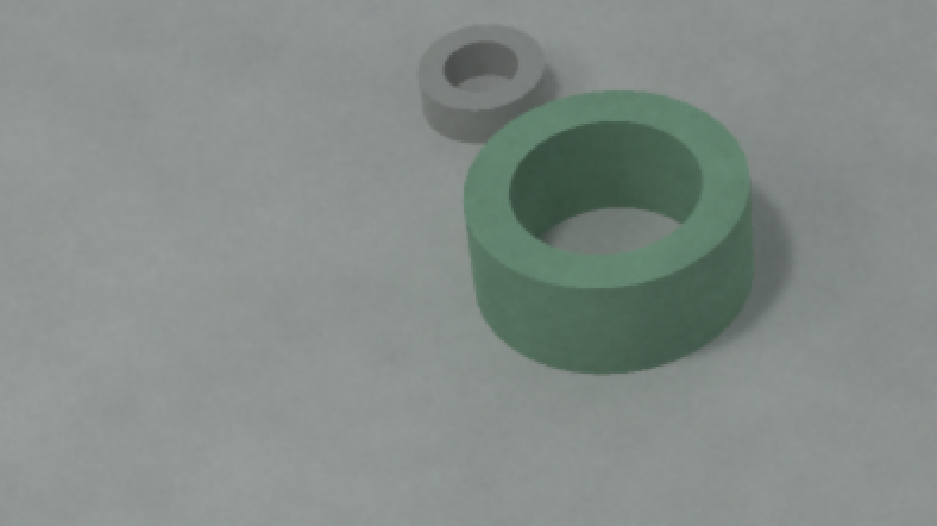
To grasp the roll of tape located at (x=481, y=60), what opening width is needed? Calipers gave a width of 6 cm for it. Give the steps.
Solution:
True size: about 6.0 cm, as given
Answer: 6.0 cm
